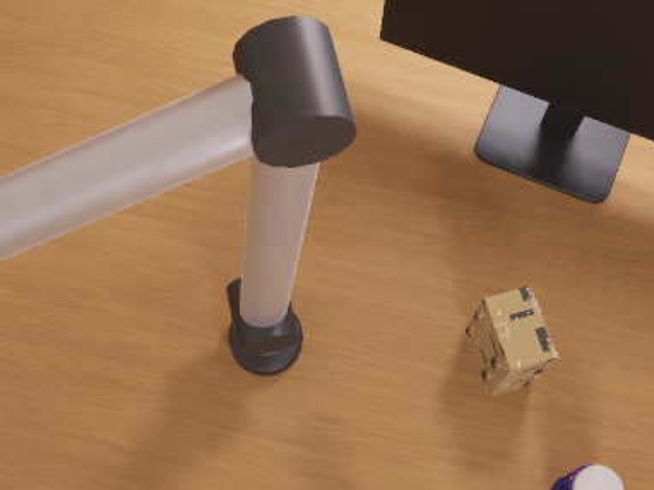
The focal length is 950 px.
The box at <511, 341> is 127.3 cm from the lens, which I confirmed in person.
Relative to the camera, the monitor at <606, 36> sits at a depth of 128.6 cm.
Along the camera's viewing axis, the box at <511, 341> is 127.3 cm out.
